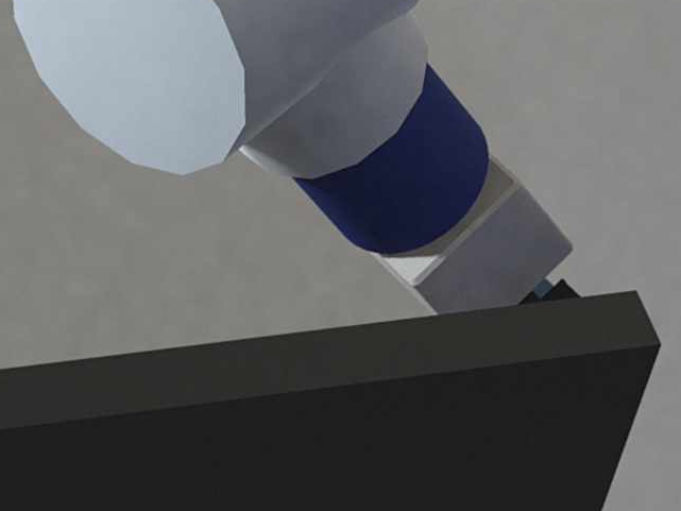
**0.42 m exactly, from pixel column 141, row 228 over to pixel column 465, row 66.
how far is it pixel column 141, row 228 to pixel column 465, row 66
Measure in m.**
0.42 m

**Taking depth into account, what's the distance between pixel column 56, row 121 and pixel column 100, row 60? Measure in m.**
2.44 m

